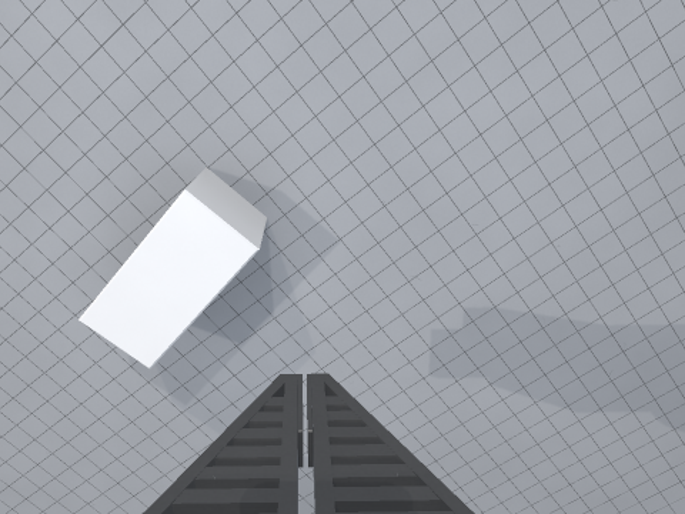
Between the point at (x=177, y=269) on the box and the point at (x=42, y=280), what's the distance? 87 mm
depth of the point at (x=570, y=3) 188 mm
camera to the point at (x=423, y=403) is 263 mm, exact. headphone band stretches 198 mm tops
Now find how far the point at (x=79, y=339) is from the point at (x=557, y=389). 247 mm
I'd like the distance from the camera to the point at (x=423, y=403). 263 mm
